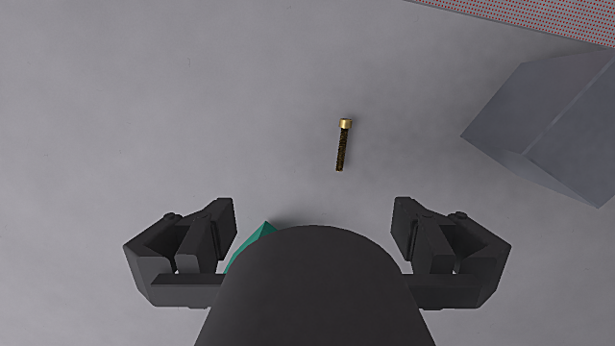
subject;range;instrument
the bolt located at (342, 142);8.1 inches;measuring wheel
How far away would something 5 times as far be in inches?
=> 40.5 inches
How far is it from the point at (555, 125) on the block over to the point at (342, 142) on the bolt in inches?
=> 5.2 inches
